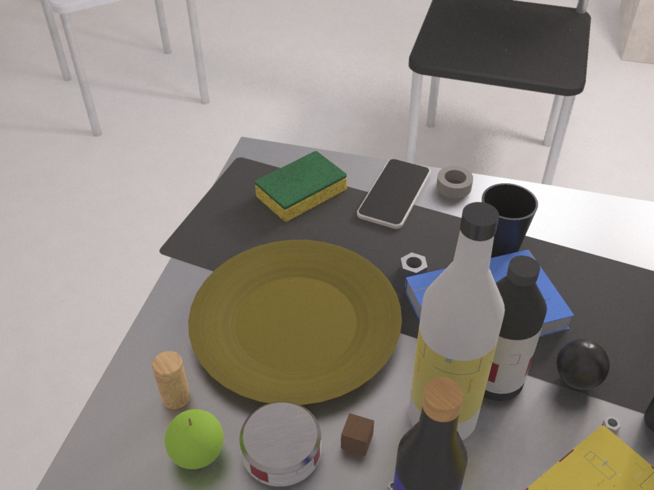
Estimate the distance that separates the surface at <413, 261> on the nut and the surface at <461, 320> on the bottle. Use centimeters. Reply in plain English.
Straight line: 32.2 centimeters.

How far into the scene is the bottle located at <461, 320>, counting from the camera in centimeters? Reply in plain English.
It's about 65.8 centimeters away.

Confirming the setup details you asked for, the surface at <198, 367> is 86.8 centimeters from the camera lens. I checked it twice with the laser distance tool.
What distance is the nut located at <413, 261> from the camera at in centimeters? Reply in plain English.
That's 97.6 centimeters.

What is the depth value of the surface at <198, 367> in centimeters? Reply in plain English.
It's 86.8 centimeters away.

